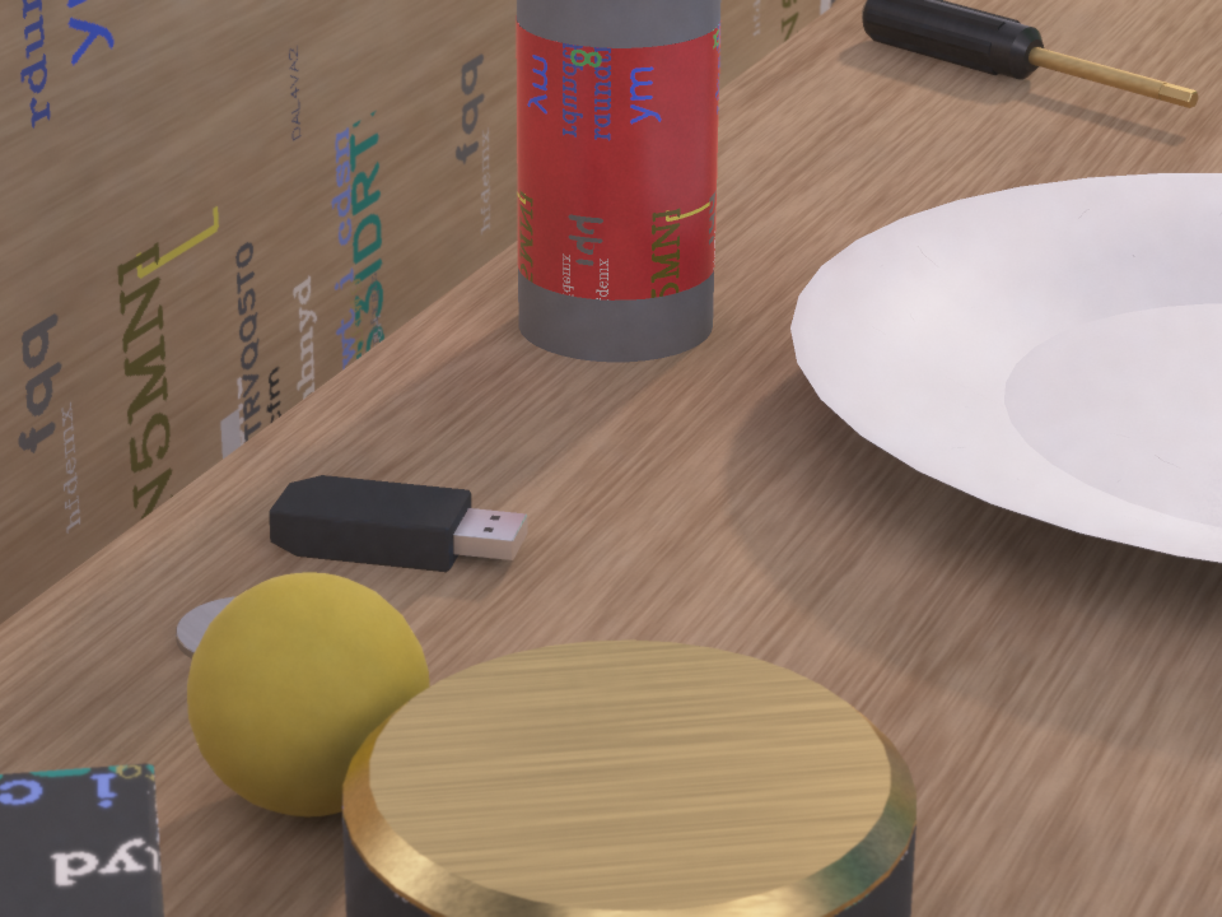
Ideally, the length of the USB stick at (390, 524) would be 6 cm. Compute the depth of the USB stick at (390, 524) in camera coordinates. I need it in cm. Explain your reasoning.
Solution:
True size ≈ 5.0 cm
Edges: (270, 511), (523, 537)
Apparent size = √((523 - 270)² + (537 - 511)²) = 254 px
Focal length ≈ 2950 px
Depth = focal length · true size / apparent size = 2950 · 5.0 / 254 = 58.1 cm
